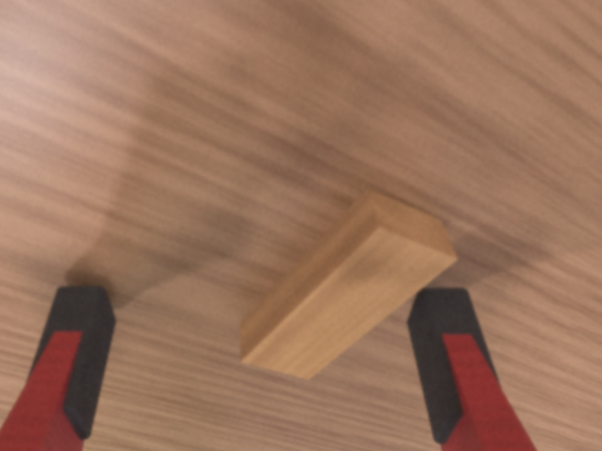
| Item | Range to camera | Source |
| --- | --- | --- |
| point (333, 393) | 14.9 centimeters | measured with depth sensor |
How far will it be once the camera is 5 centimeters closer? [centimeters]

Going by the figure you gave, it's 9.9 centimeters.

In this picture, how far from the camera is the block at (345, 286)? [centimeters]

Depth: 9.9 centimeters.

